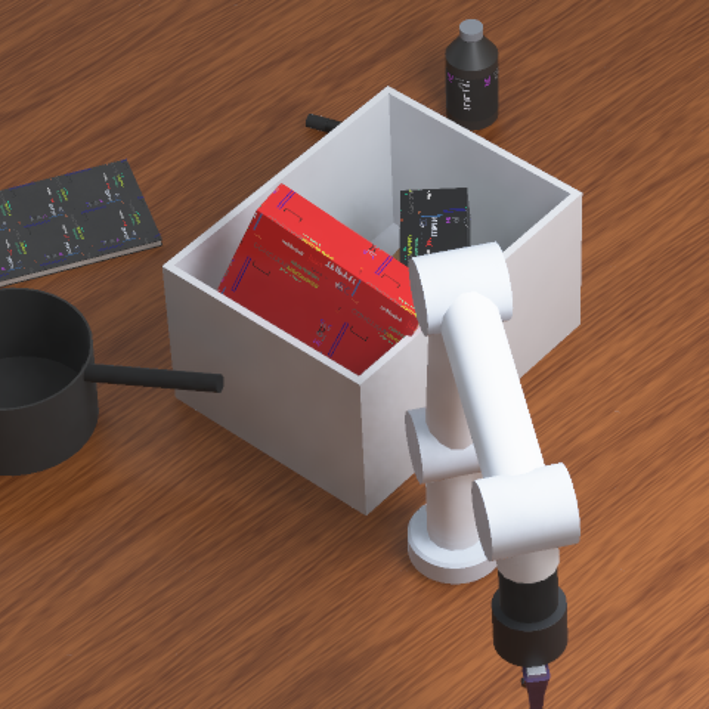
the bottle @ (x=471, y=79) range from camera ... 4.52 m
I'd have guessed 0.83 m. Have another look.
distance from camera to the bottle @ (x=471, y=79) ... 4.52 m
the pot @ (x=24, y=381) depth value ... 4.27 m
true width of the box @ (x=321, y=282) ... 0.15 m
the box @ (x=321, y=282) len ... 0.22 m
